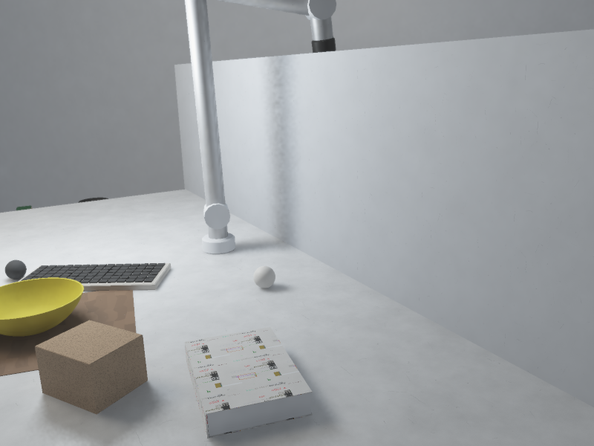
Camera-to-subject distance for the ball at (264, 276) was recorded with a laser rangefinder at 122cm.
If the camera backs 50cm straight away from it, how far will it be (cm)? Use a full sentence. That comes to 172cm.
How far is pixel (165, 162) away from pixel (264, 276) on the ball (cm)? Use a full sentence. The distance from pixel (264, 276) on the ball to pixel (165, 162) is 309cm.
